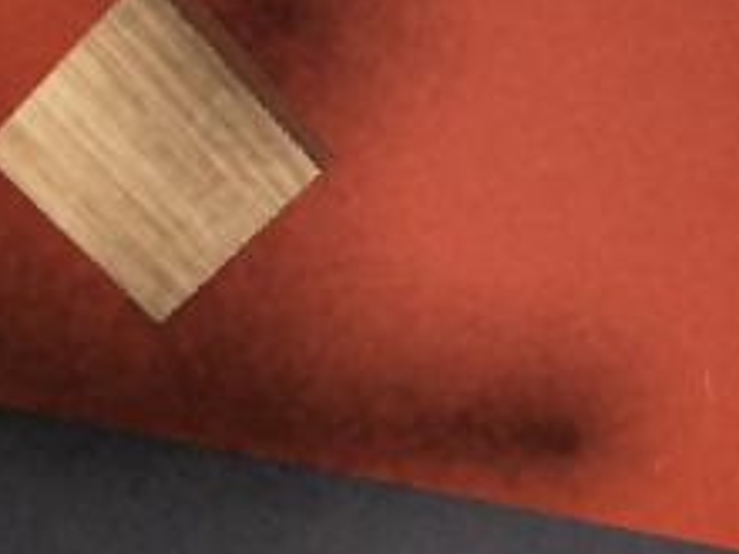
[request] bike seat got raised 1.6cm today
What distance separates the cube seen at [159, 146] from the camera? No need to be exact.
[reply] 16cm
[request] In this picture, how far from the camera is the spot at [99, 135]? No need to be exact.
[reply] 16cm
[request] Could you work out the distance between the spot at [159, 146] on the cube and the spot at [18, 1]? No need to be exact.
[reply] 7cm
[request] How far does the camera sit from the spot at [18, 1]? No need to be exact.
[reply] 20cm
